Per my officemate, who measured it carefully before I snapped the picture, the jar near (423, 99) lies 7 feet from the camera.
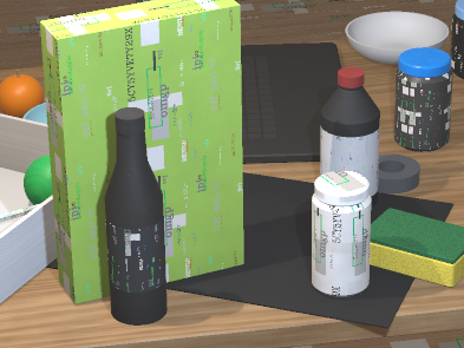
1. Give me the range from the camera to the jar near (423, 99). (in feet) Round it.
7 feet
